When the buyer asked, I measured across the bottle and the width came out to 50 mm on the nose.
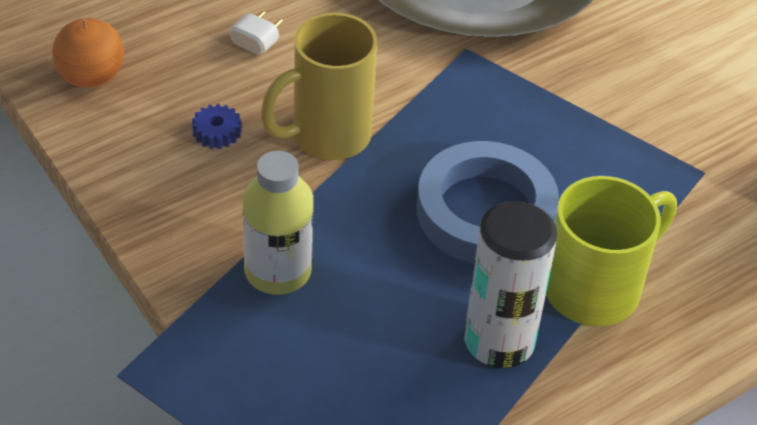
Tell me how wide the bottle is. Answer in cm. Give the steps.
Physical span: about 5.0 cm (given)
No estimate is needed, so the answer is 5.0 cm.
